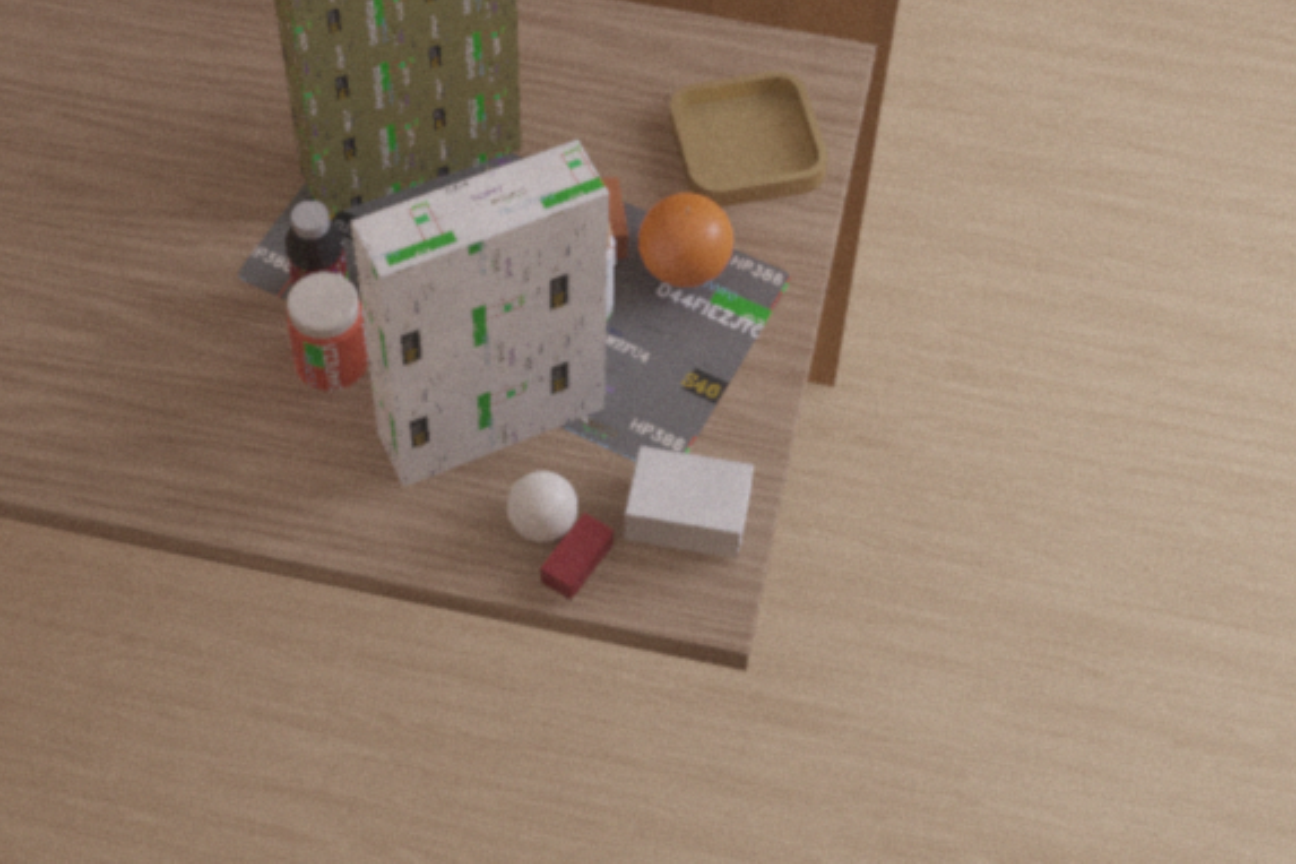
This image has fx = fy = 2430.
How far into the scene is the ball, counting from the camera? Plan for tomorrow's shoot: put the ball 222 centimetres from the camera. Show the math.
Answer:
Actual size ≈ 5.4 cm
Edge pixels: (517, 530), (565, 482)
Size in pixels = √((565 - 517)² + (530 - 482)²) = 68 px
Depth = focal length × actual size / size in pixels = 2430 × 5.4 / 68 = 193.0 cm
